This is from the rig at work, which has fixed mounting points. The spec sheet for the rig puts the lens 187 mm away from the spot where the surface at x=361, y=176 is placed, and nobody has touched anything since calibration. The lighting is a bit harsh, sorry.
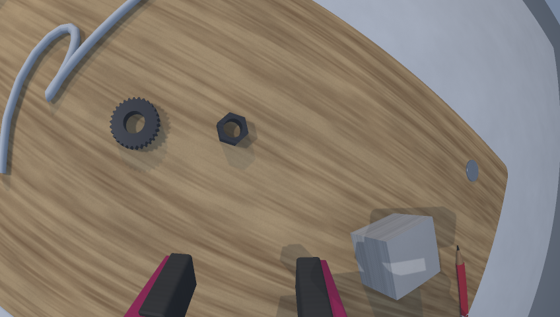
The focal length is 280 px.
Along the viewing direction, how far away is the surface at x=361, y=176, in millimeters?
187
